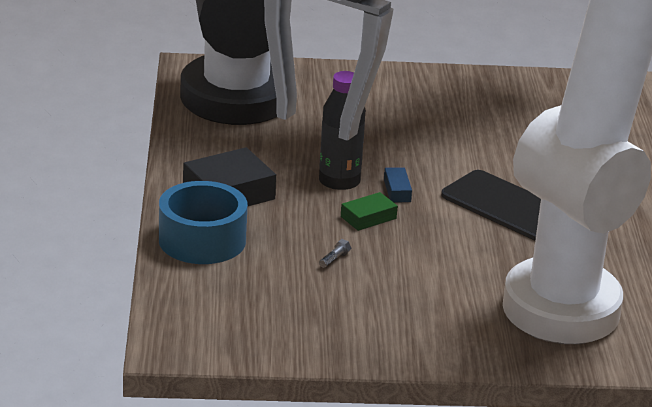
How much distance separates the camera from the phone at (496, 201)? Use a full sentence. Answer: In camera coordinates, the phone at (496, 201) has a depth of 2.12m.
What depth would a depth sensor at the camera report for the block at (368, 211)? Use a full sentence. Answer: The distance between the lens and the block at (368, 211) is 2.07m.
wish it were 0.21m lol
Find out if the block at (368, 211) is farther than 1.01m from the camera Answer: Yes.
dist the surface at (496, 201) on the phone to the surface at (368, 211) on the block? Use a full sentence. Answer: The 3D distance between the surface at (496, 201) on the phone and the surface at (368, 211) on the block comes to 0.16m.
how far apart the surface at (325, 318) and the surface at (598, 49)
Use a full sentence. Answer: Taking depth into account, the surface at (325, 318) and the surface at (598, 49) are 0.4m apart.
